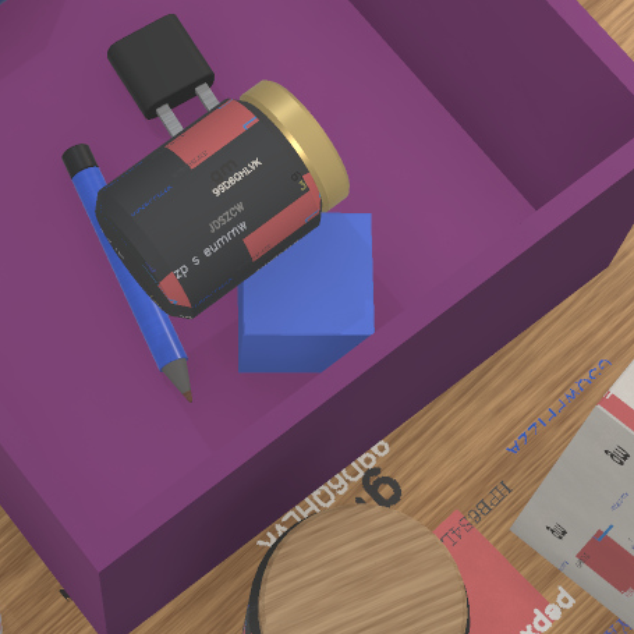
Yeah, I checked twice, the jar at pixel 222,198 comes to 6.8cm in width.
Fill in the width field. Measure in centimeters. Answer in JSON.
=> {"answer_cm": 6.8}
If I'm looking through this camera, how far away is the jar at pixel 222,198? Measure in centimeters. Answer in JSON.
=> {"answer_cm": 90.8}
